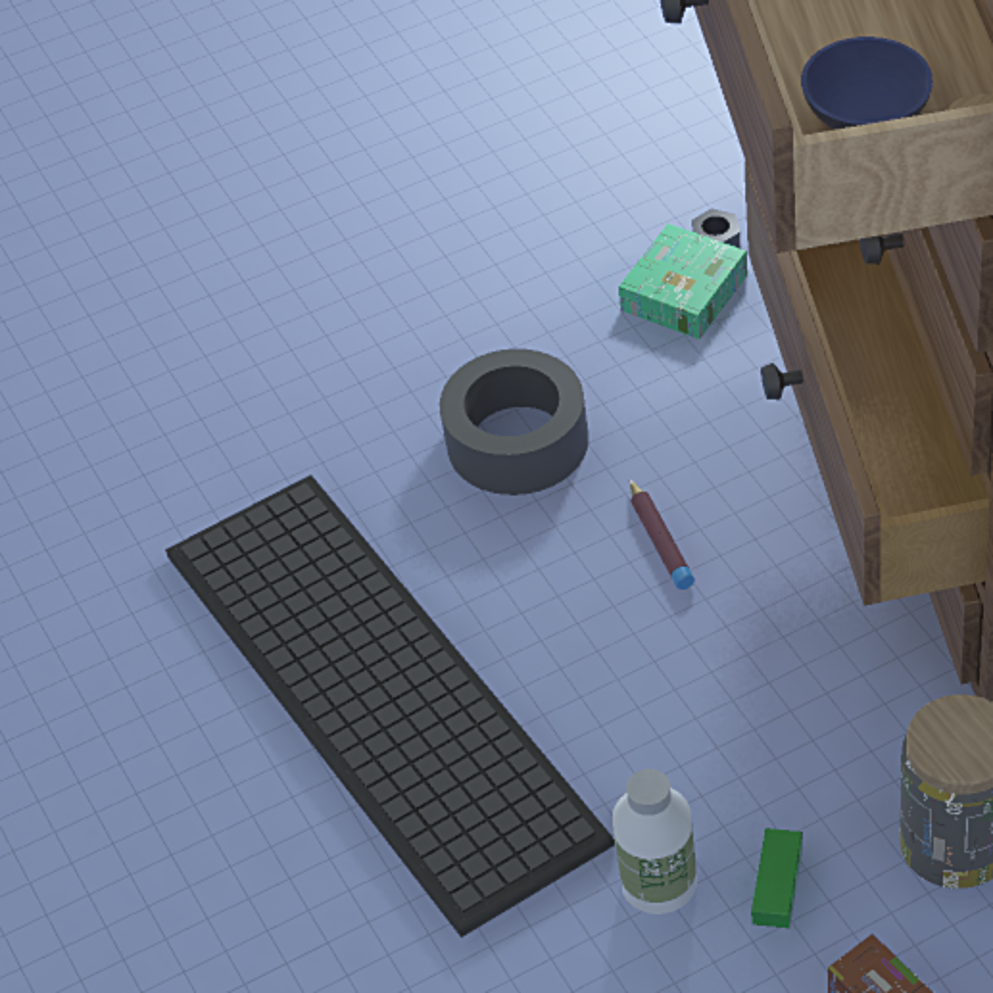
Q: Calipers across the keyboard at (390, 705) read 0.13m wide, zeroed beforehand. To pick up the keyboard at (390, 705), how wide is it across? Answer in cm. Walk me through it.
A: Physical size = 13.0 cm (your figure)
Answer: 13.0 cm
